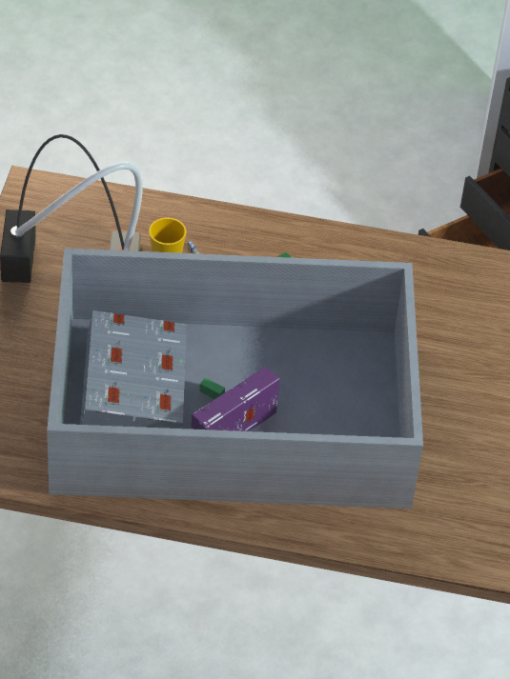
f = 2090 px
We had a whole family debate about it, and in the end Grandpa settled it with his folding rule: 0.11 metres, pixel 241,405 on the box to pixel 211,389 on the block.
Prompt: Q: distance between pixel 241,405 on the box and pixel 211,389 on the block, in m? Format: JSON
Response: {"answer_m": 0.11}

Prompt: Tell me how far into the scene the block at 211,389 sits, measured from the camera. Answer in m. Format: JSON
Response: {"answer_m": 3.22}

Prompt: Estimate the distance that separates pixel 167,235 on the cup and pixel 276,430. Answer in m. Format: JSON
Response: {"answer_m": 0.41}

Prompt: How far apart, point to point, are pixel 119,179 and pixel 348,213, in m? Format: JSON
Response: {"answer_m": 0.5}

